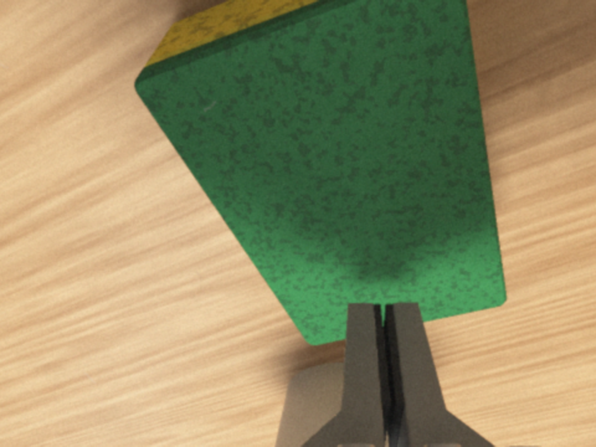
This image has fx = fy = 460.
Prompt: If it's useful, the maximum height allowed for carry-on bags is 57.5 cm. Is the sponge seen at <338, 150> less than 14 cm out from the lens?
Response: Yes

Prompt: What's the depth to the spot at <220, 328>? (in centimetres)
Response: 20.7 cm

